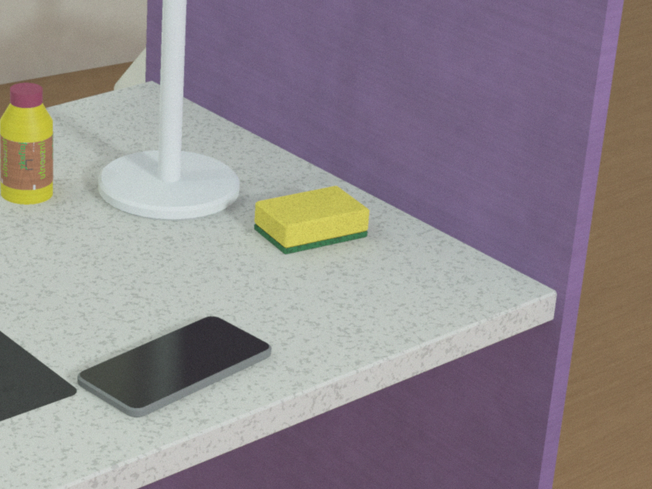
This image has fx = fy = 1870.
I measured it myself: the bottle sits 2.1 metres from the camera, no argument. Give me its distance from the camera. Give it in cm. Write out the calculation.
Depth = 210.0 cm (given)
So the depth is 210.0 cm.
